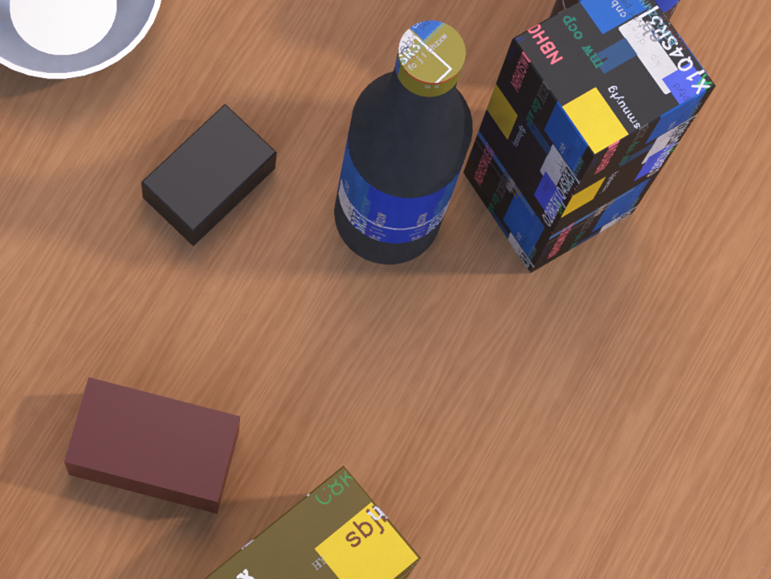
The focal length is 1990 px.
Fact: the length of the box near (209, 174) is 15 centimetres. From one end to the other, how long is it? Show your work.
True span = 15.0 cm (your figure)
Answer: 15.0 cm
